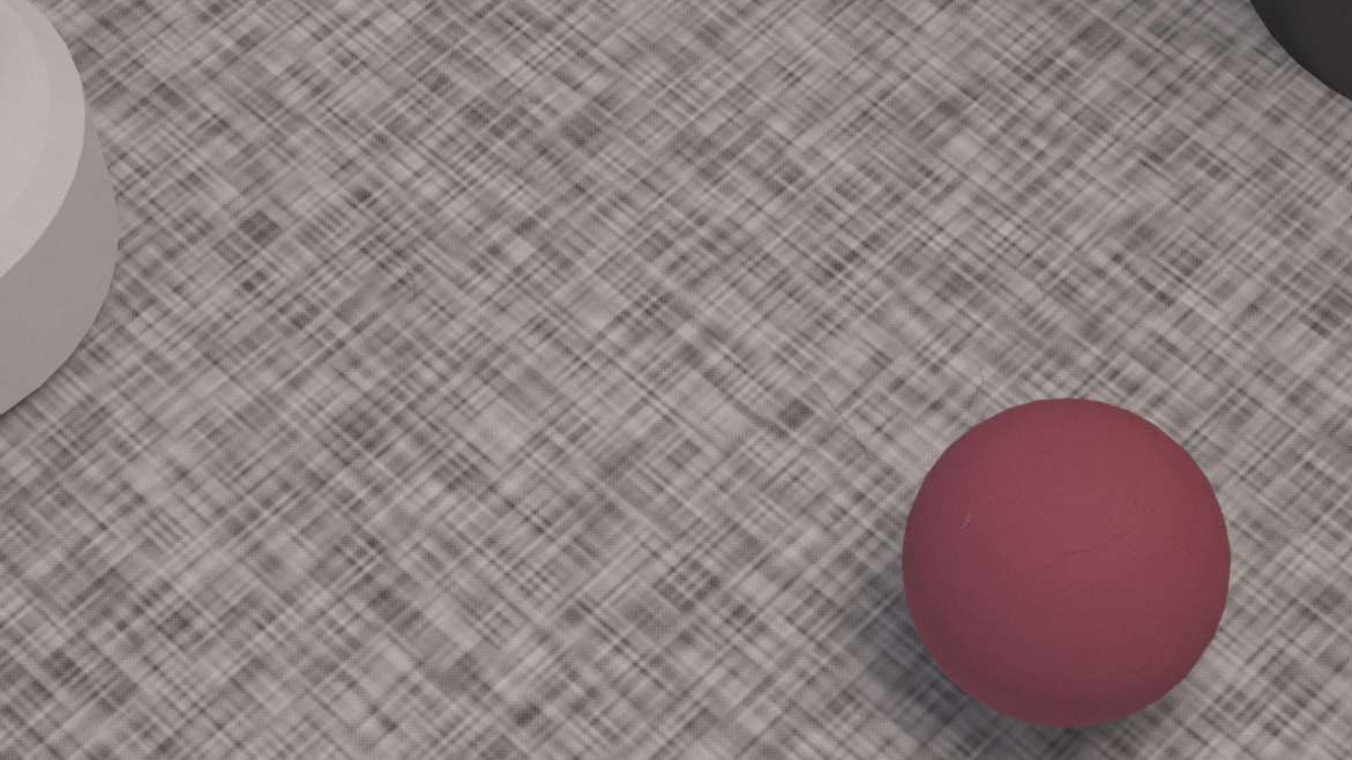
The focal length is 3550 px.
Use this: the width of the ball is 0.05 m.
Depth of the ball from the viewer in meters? ~0.525 m
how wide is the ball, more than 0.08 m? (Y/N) N
